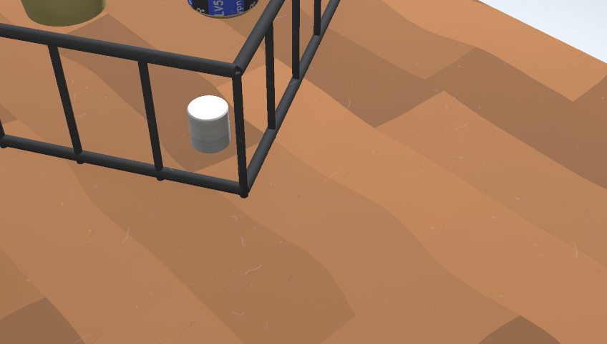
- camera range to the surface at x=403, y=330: 15.2 in
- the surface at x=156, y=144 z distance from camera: 17.3 in
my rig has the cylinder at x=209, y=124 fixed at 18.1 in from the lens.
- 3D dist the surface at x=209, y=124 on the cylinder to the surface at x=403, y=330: 6.4 in
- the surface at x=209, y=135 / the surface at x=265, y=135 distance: 1.3 in
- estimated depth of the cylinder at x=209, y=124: 18.1 in
